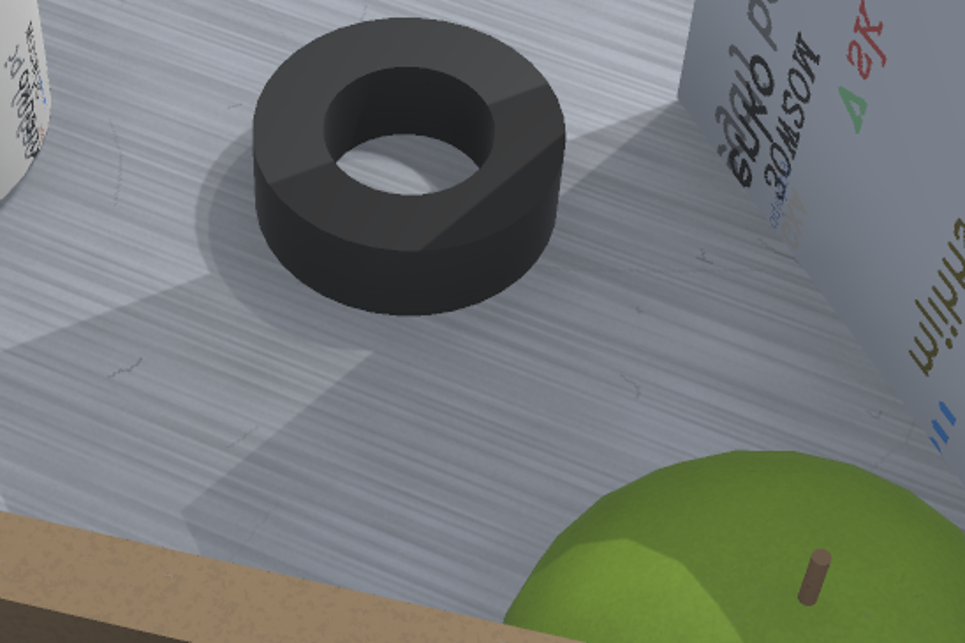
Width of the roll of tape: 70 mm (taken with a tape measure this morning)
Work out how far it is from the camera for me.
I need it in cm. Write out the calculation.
Physical span ≈ 7.0 cm, as given
Edges: (254, 166), (562, 166)
Span in pixels = 562 − 254 = 308 px
Focal length ≈ 2170 px
Depth = focal length × physical span / span in pixels = 2170 × 7.0 / 308 = 49.3 cm
